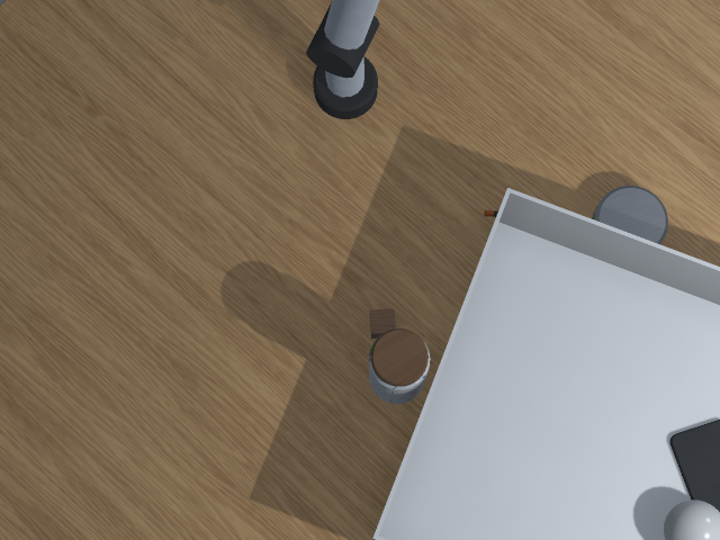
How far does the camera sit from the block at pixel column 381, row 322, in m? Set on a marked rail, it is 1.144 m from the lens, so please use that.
The depth is 1.144 m.
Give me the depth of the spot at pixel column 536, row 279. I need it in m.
Depth: 1.175 m.
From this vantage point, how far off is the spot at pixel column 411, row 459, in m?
Depth: 1.134 m.
